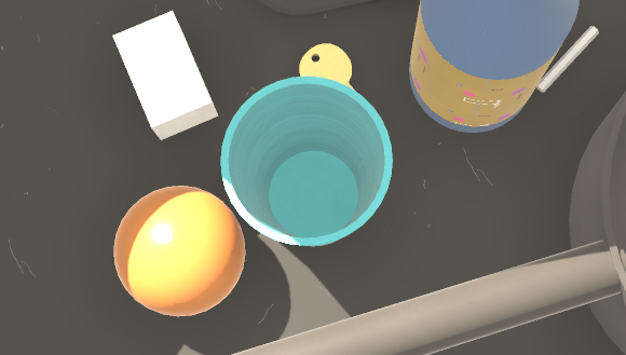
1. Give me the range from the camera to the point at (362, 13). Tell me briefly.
Roughly 63 centimeters.
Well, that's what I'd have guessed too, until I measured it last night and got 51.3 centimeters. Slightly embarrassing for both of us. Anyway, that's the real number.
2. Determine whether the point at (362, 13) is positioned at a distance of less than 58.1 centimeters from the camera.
yes
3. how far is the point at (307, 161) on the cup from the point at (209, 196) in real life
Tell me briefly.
4.7 centimeters
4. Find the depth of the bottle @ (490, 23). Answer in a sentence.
The camera is 38.7 centimeters from the bottle @ (490, 23).
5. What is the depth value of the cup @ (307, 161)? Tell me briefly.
Depth: 50.1 centimeters.
